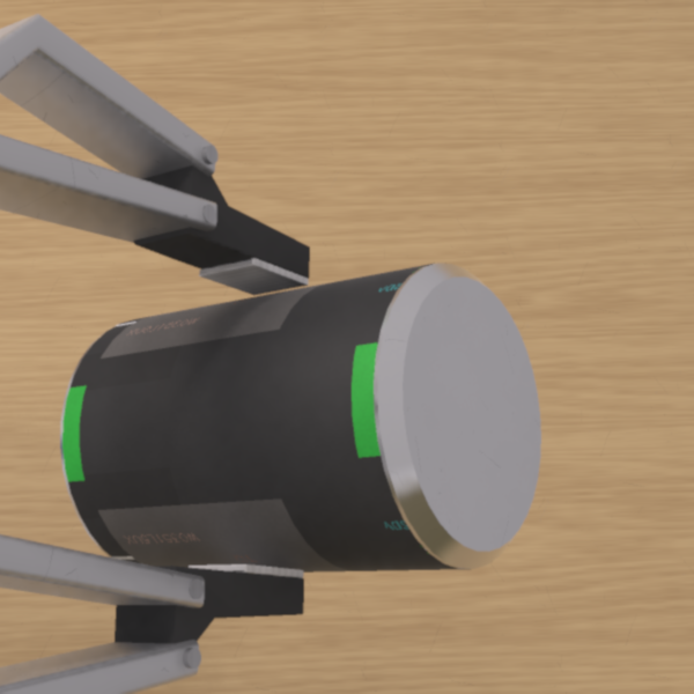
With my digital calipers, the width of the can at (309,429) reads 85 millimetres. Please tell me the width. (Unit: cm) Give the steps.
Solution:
Actual size ≈ 8.5 cm (given)
Answer: 8.5 cm
